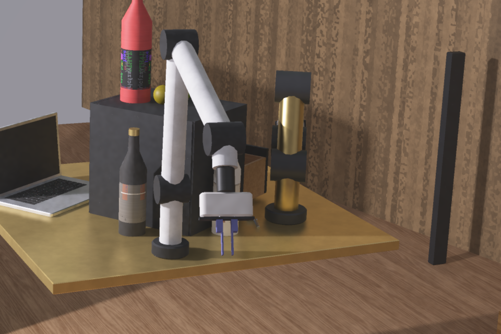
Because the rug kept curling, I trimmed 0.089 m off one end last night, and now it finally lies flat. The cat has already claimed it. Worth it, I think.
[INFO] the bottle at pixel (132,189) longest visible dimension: 0.3 m
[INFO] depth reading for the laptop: 3.8 m
